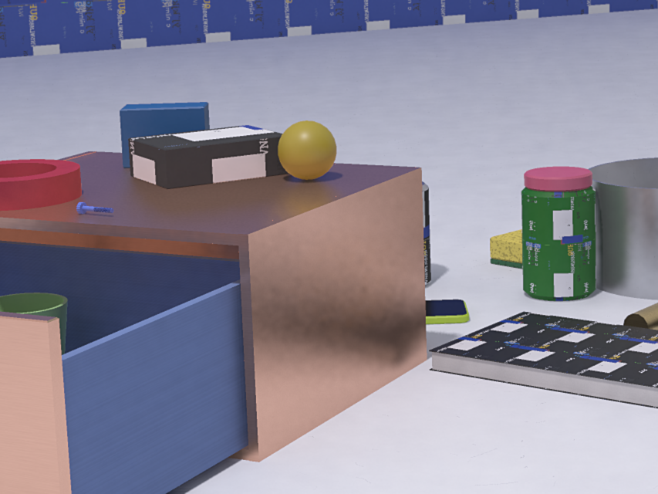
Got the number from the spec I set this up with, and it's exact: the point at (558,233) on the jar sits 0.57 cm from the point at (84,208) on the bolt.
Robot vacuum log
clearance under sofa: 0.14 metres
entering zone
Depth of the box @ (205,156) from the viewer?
1.55 metres

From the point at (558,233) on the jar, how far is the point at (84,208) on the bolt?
I think there's been a mix-up: it looks like 0.57 metres, not 0.57 cm.

